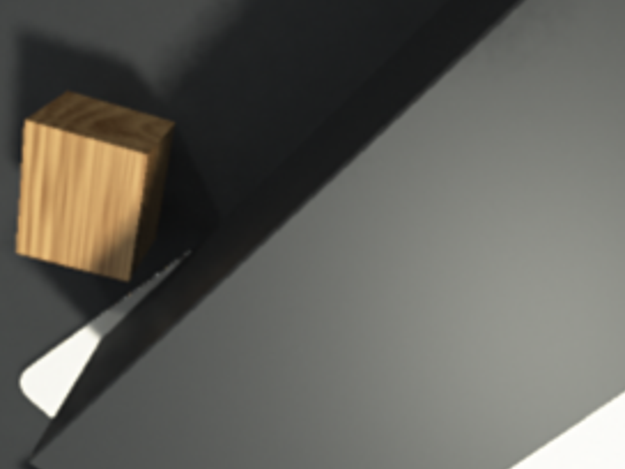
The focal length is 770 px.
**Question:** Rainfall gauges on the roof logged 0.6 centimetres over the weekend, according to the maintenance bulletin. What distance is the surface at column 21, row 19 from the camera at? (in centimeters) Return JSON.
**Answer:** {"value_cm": 24.1}

